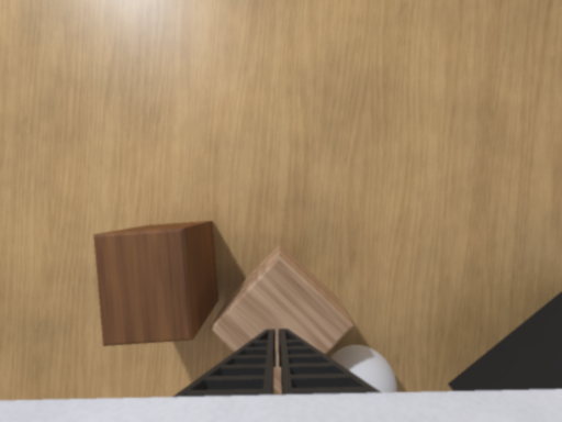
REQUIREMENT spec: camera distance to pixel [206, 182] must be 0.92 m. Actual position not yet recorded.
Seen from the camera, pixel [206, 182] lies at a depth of 0.201 m.
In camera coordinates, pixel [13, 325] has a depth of 0.204 m.
